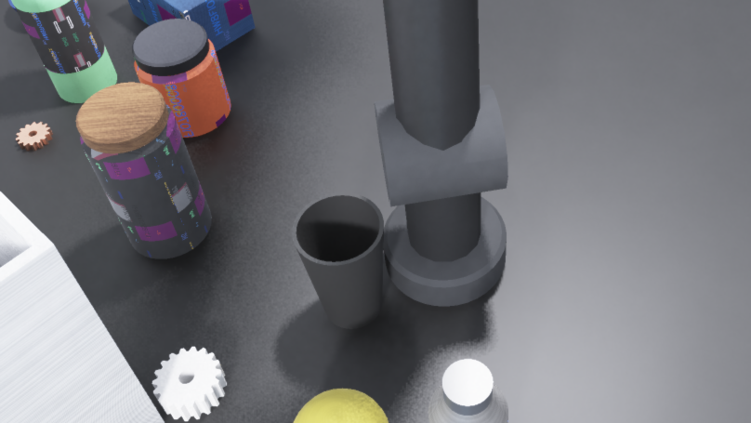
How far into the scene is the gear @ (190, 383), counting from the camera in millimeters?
Approximately 622 mm.

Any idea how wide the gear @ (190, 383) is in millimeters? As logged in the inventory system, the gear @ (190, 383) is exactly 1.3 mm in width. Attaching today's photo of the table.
I think there's been a mix-up: it looks like 49 mm, not 1.3 mm.

